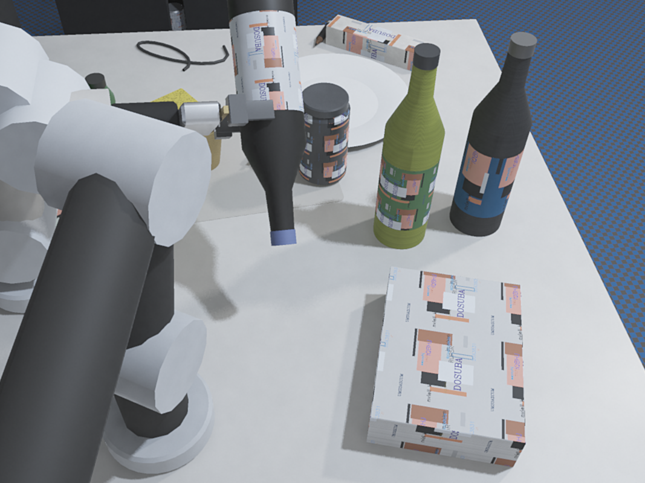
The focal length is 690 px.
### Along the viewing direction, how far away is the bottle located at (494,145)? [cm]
87.9 cm

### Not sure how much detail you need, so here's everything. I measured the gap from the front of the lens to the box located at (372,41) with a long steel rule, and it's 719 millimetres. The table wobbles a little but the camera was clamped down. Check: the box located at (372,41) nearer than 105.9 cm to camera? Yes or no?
yes

